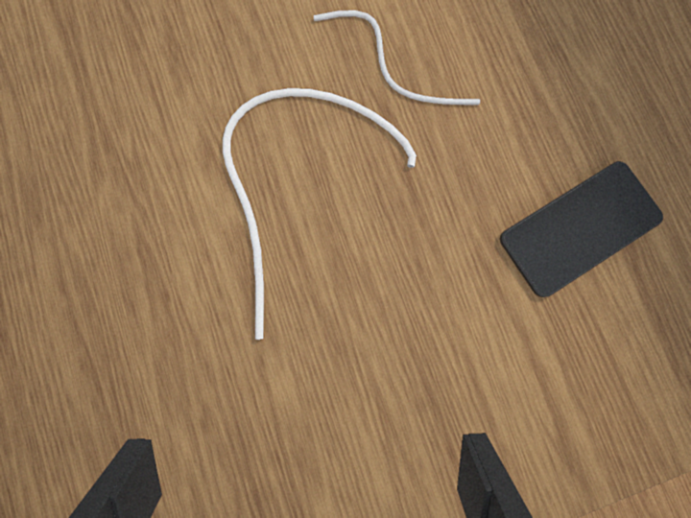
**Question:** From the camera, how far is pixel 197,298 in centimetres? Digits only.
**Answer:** 34

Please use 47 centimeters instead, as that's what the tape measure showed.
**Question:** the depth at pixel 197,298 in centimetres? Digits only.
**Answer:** 47

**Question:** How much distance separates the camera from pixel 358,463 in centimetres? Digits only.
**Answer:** 45

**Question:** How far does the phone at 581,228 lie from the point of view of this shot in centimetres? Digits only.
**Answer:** 49

